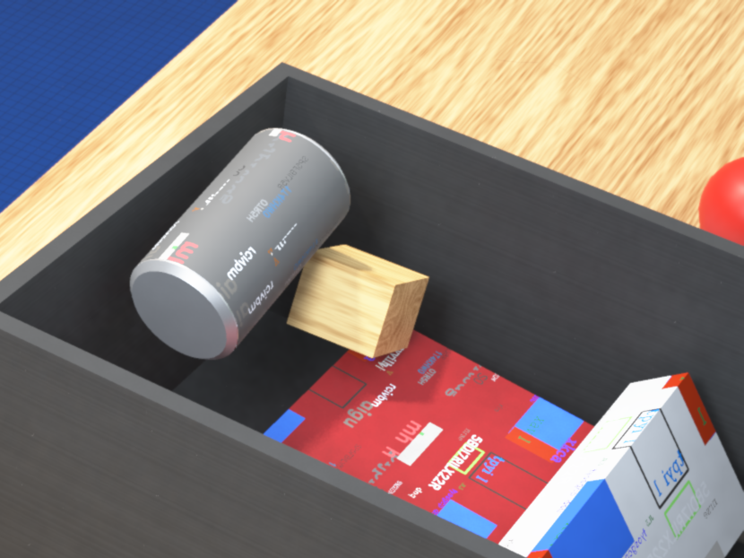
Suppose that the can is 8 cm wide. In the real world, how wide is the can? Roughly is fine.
8 cm

